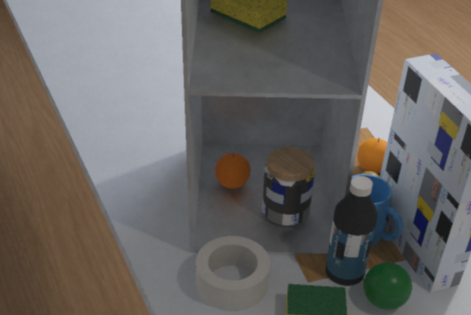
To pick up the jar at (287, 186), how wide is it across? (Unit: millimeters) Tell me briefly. Around 81 mm, I'd say.
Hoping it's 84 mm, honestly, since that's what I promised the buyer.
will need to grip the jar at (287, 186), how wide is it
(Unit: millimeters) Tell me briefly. Just about 81 mm.
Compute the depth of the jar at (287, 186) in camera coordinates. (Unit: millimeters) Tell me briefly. 1091 mm or so.
